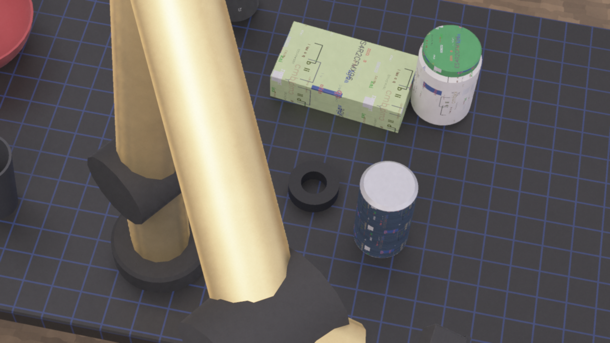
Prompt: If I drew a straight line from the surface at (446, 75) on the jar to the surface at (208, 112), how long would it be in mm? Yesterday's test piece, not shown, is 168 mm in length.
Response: Roughly 638 mm.

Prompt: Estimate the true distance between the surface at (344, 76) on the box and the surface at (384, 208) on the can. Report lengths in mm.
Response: ~247 mm

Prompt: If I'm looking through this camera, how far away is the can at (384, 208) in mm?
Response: 1353 mm, roughly.

